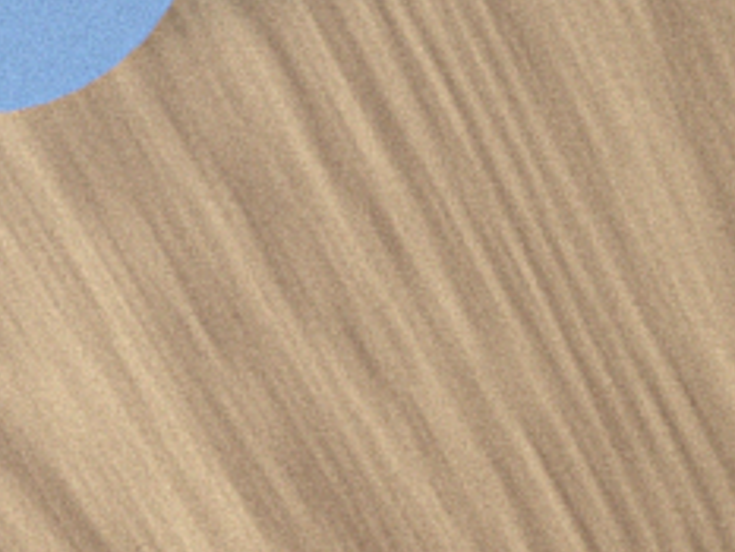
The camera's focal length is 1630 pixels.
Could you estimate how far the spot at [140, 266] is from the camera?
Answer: 24 cm
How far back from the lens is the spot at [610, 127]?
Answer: 24 cm
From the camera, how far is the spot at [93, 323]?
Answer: 24 cm
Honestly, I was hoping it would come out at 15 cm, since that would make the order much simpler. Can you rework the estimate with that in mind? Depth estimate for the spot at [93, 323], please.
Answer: 24 cm
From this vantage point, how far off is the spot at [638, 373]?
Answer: 25 cm
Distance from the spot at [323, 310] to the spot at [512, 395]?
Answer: 3 cm
